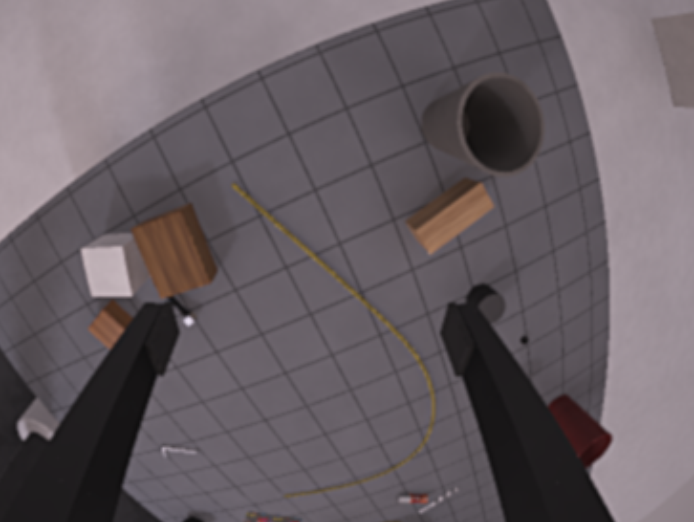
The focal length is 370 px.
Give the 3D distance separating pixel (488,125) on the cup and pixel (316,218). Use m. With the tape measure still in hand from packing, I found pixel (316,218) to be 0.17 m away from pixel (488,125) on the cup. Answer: 0.17
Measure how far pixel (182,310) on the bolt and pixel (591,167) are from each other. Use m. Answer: 0.457
